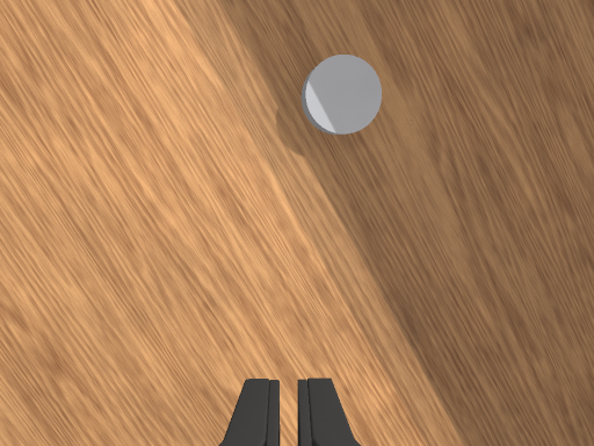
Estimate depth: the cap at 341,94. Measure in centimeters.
30.2 cm
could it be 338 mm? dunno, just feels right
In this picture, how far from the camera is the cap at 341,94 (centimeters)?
30.2 cm
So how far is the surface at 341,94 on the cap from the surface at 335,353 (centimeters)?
17 cm
